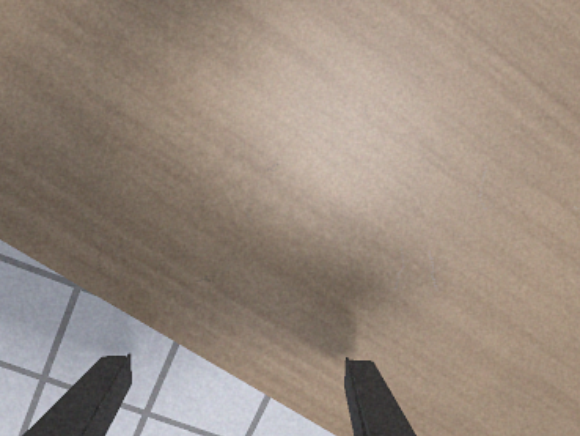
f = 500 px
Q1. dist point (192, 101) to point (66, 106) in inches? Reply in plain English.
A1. About 1.2 inches apart.

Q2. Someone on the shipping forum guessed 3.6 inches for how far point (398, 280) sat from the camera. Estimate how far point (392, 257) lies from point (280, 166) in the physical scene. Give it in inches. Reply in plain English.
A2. ~1.5 inches

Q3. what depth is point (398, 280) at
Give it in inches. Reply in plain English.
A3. Approximately 5.4 inches.

